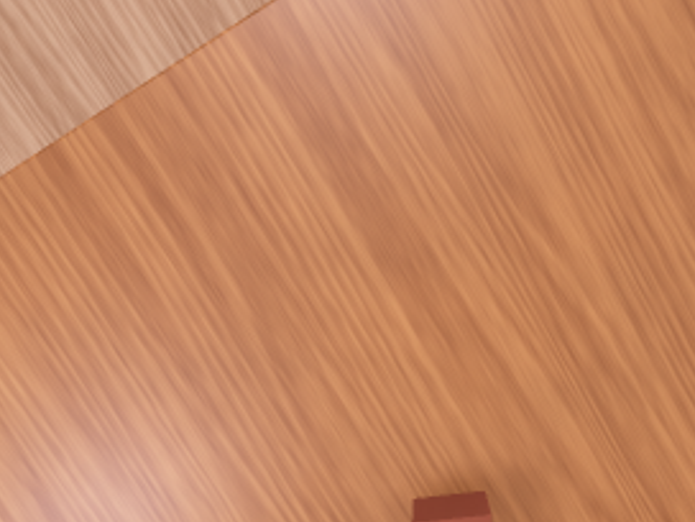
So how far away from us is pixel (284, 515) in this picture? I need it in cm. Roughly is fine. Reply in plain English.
Depth: 42 centimetres.
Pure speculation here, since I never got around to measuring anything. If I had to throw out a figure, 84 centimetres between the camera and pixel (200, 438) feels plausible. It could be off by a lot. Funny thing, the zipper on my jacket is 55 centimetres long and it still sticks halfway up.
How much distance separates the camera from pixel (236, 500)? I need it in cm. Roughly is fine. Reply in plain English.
That's 42 centimetres.
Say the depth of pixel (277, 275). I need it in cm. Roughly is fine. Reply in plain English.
It's roughly 42 centimetres from the lens.
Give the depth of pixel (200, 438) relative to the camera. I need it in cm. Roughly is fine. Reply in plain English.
Somewhere near 42 centimetres.
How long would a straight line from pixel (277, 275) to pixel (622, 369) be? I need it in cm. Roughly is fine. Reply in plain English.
It comes to 19 centimetres.
